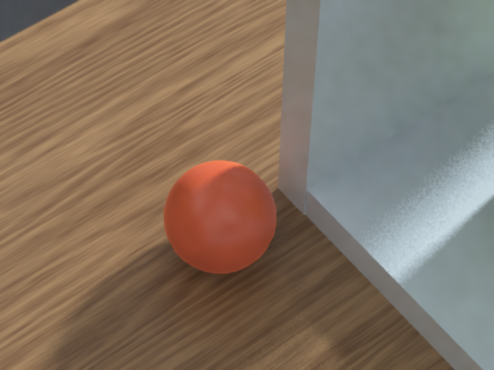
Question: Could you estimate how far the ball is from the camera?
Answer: 43.6 centimeters

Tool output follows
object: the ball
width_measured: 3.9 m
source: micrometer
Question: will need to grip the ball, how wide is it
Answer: That 3.9 m doesn't fit this picture. I'd estimate 3.9 centimeters.

